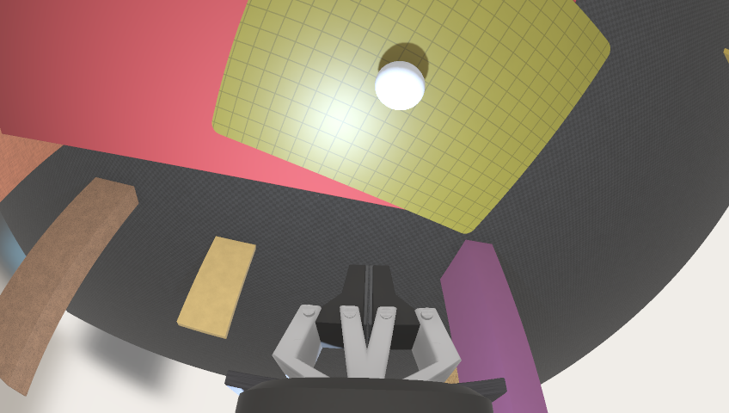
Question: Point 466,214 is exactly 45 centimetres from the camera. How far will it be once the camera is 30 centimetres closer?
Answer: Going by the figure you gave, it's 15 centimetres.

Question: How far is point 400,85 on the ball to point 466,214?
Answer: 25.4 centimetres

